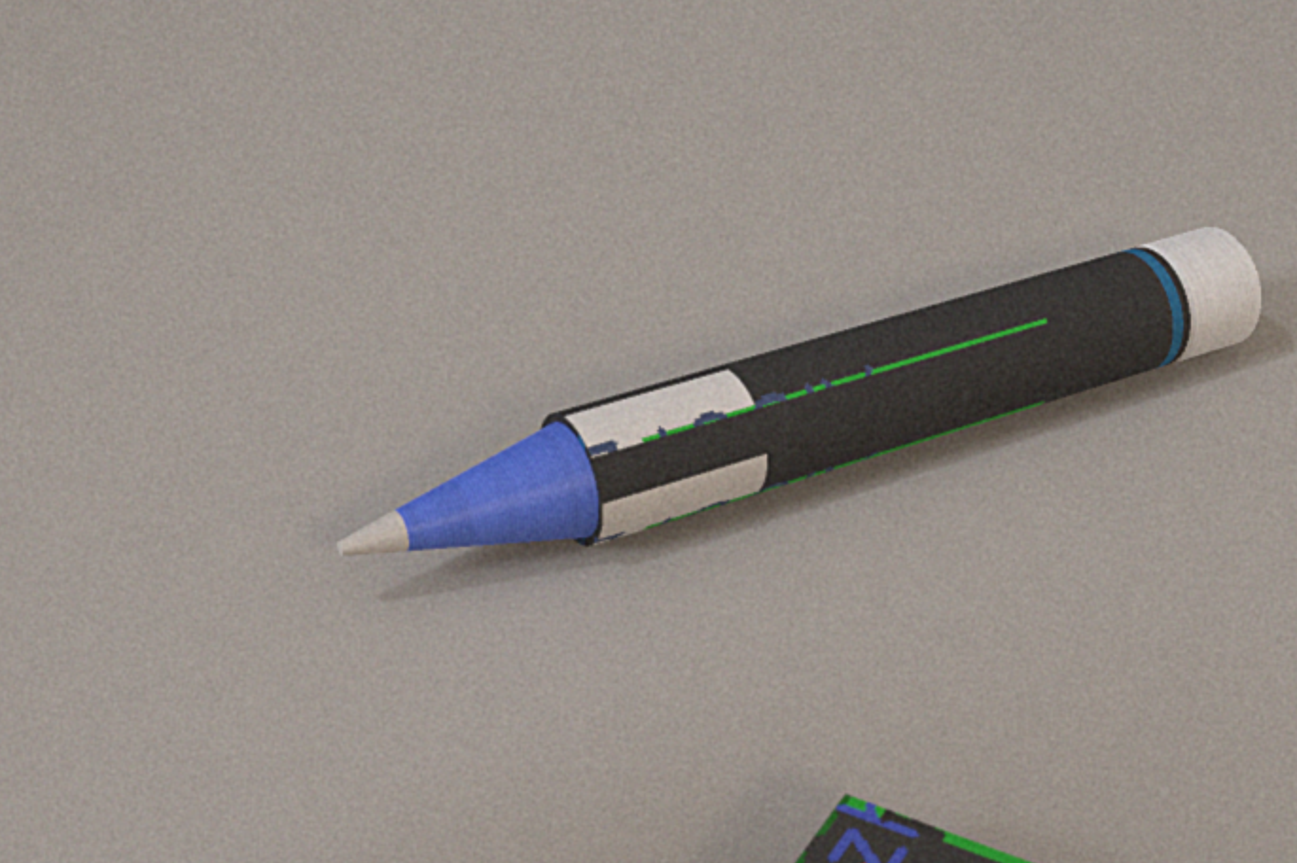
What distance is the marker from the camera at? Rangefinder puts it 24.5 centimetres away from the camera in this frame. 24.5 centimetres
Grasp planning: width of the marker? 1.3 centimetres
